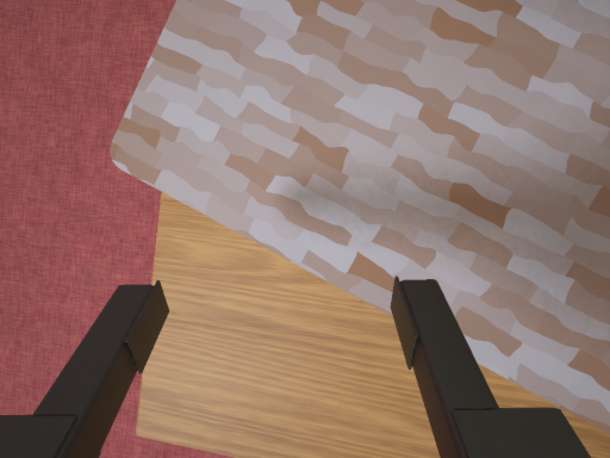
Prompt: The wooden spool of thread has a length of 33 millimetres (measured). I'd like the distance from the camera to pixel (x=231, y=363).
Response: approx. 182 millimetres

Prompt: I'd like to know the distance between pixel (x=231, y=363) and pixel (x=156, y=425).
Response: approx. 56 millimetres

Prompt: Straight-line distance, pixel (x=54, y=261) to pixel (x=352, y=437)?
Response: approx. 1040 millimetres

